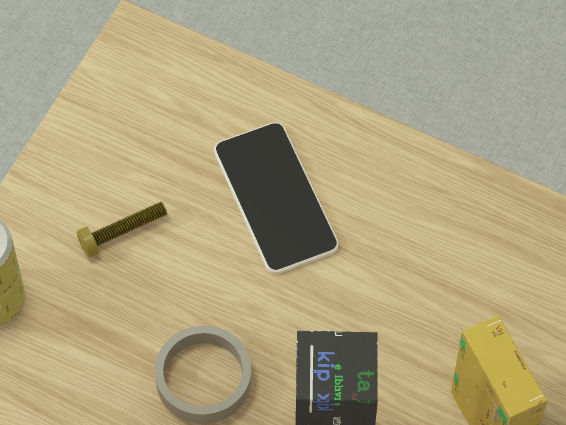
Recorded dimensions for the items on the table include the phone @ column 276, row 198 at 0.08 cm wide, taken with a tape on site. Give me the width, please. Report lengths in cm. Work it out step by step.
0.08 cm can't be right, so I'll go by the picture.
Depth: about 215.7 cm
Edges: (241, 213), (310, 182)
Size in pixels = sqrt((310 - 241)^2 + (213 - 182)^2) = 76 px
Focal length: about 2150 px
Actual size = depth * size in pixels / focal length = 215.7 * 76 / 2150 = 7.6 cm
